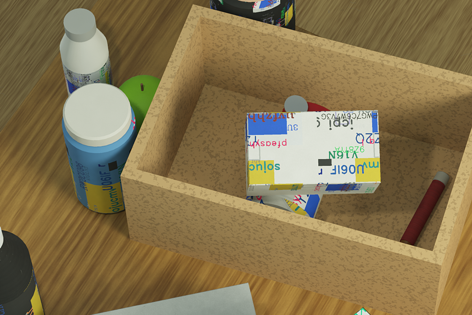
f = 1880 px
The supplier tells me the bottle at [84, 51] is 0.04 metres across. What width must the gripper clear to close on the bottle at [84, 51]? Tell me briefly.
Edge to edge, the bottle at [84, 51] spans 0.04 metres.
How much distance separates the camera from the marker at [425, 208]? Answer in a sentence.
Along the camera's viewing axis, the marker at [425, 208] is 1.59 metres out.
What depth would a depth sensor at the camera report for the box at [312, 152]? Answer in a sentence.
Measured from the camera, the box at [312, 152] is 1.49 metres away.
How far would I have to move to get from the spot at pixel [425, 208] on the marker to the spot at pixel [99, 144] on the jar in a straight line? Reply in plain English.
Straight-line distance, the spot at pixel [425, 208] on the marker to the spot at pixel [99, 144] on the jar: 0.29 metres.
